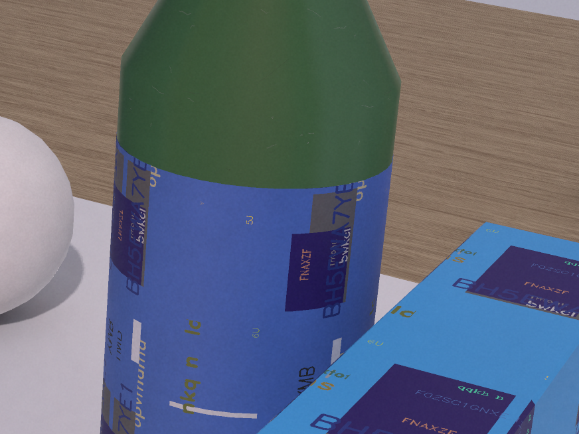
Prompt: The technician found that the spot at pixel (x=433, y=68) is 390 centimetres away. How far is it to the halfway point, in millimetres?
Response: 1950 mm

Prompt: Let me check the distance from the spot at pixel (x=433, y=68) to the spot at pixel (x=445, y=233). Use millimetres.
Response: Approximately 1188 mm

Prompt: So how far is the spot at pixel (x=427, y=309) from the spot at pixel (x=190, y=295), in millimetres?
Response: Approximately 52 mm

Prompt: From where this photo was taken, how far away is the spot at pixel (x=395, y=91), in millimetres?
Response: Approximately 329 mm

